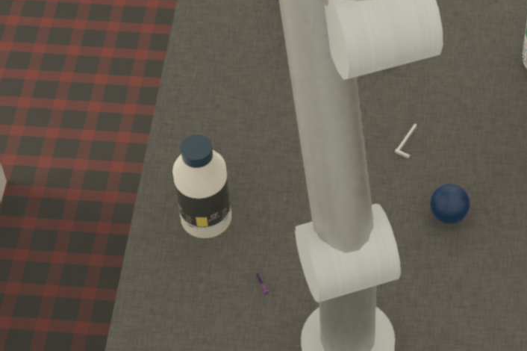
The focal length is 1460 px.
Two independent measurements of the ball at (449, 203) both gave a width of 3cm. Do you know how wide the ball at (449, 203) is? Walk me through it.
True size = 3.0 cm (from the question)
No estimate is needed, so the answer is 3.0 cm.
